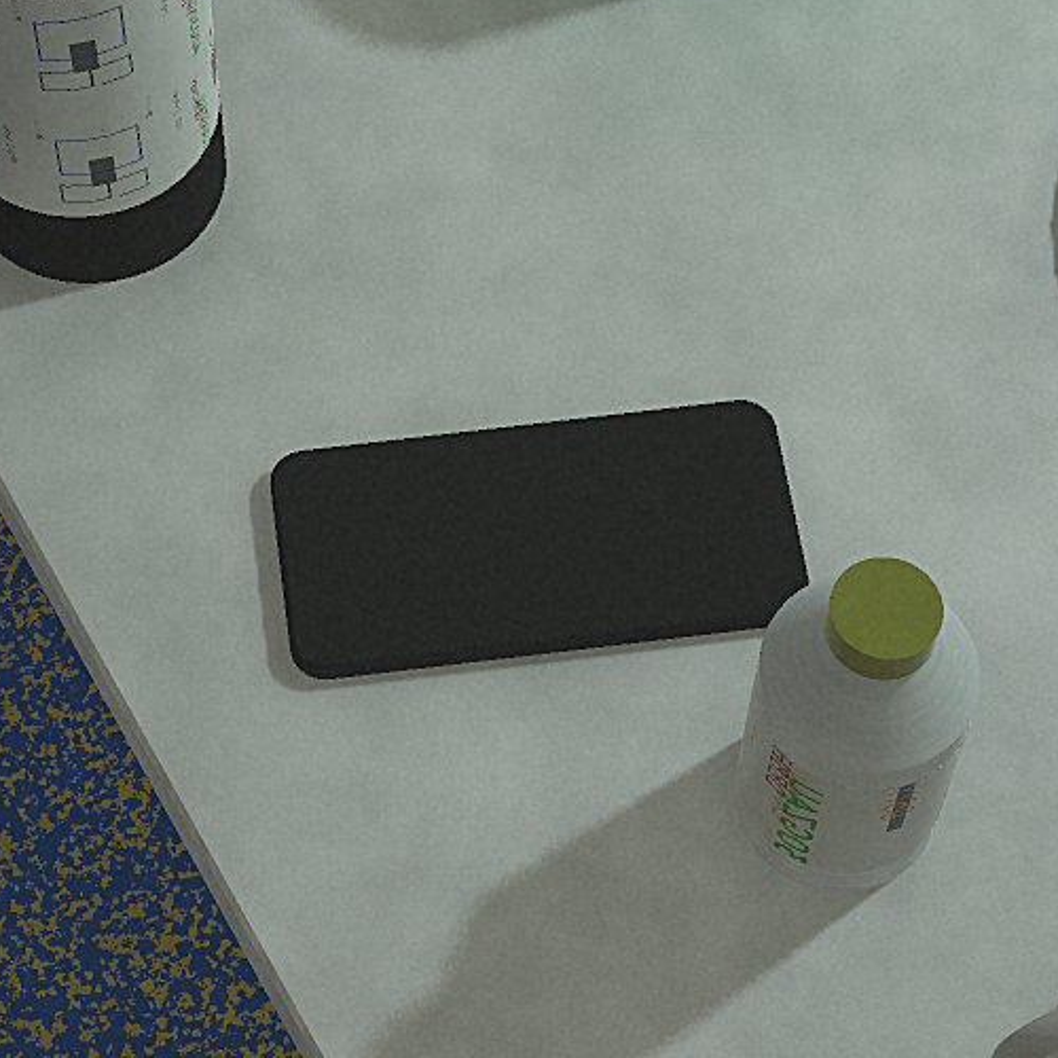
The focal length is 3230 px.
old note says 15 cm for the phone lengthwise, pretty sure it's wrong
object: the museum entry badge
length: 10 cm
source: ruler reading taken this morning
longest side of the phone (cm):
16
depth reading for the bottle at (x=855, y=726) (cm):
86
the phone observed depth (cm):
100
